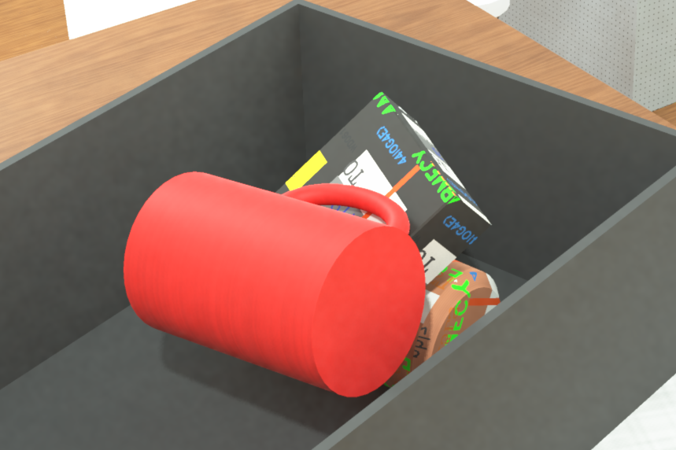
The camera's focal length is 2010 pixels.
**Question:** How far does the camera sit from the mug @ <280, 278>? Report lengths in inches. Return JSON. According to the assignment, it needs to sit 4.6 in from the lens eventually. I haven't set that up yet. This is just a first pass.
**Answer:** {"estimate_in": 32.4}

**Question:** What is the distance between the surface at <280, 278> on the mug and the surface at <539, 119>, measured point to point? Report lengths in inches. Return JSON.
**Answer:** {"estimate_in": 8.9}

